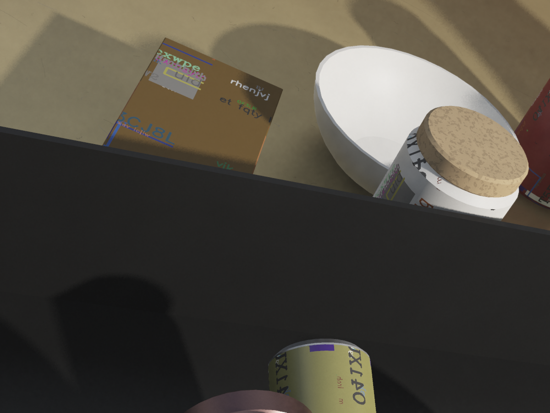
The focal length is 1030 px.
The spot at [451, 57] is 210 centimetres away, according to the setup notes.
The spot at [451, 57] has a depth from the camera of 210 centimetres.
